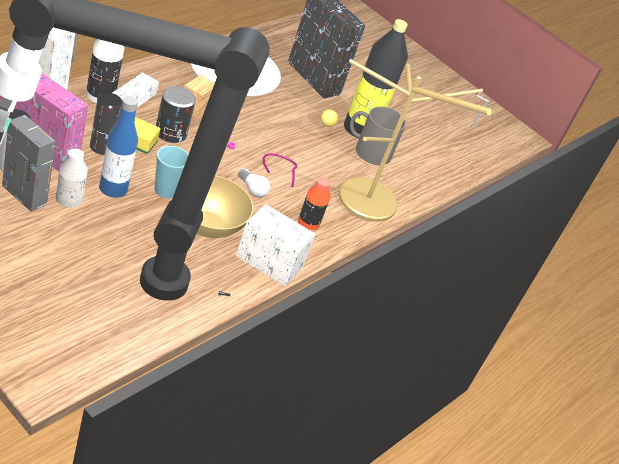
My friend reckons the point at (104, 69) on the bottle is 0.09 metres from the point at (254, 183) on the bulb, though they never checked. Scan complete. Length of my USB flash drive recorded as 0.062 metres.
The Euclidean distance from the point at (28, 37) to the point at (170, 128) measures 0.64 metres.
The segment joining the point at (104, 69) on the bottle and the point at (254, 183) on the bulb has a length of 0.43 metres.
